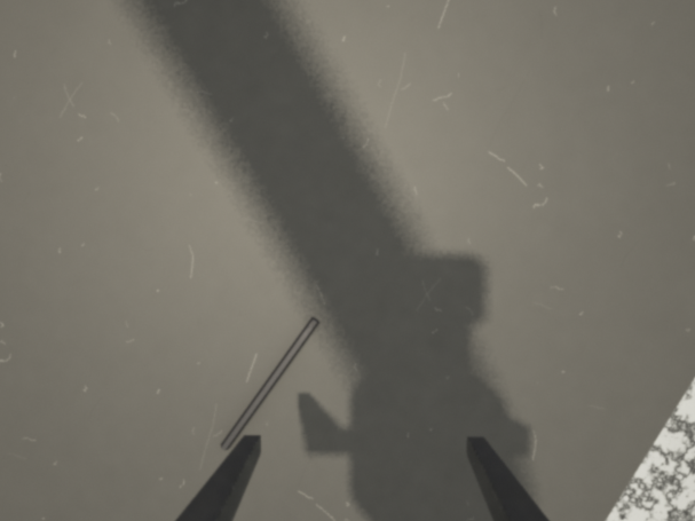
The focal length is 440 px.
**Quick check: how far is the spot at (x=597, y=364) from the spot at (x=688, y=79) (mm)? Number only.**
119

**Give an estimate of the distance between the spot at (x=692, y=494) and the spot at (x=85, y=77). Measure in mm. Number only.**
1168

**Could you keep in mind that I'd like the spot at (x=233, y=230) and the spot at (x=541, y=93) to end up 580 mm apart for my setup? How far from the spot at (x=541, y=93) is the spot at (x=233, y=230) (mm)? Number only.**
134

